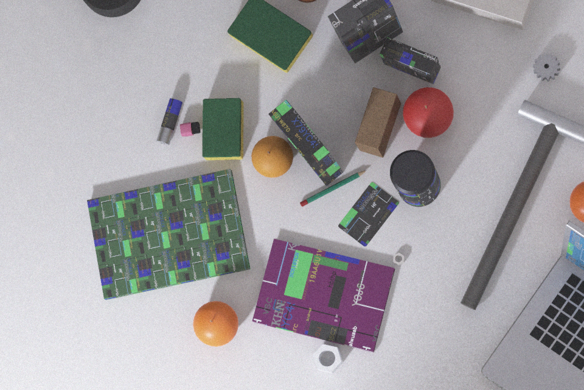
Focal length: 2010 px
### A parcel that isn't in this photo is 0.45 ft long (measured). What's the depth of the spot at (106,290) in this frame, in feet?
Along the camera's viewing axis, the spot at (106,290) is 10.1 ft out.

